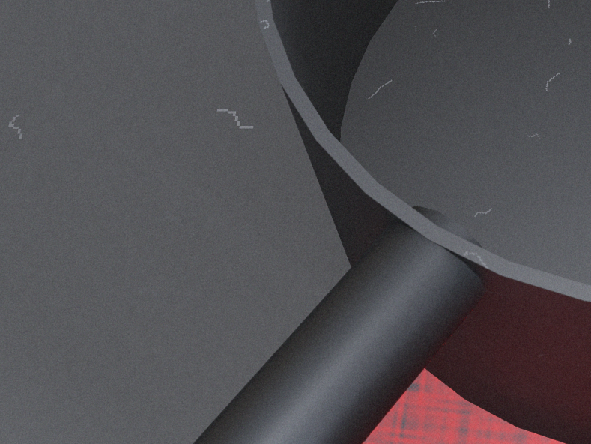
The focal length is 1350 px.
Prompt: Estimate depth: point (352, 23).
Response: In camera coordinates, point (352, 23) has a depth of 13.8 inches.

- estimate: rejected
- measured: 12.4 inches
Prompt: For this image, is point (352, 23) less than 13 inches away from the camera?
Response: yes

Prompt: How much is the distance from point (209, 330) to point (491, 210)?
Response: The vector from point (209, 330) to point (491, 210) has a length of 2.7 inches.

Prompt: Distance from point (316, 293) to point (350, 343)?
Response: The direct distance between point (350, 343) and point (316, 293) works out to 4.1 inches.

